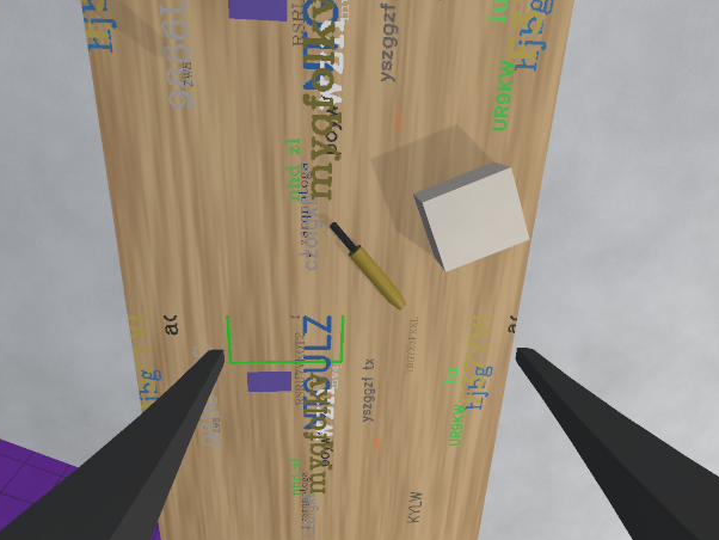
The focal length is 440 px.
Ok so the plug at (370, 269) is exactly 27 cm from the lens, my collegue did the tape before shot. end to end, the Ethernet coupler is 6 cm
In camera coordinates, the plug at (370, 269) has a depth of 27 cm.
